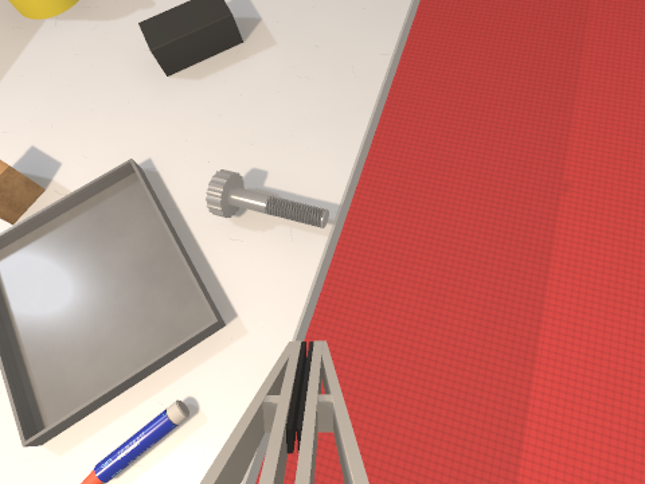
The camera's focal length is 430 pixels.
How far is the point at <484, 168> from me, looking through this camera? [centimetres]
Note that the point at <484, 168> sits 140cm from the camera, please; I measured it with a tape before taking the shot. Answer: 140cm
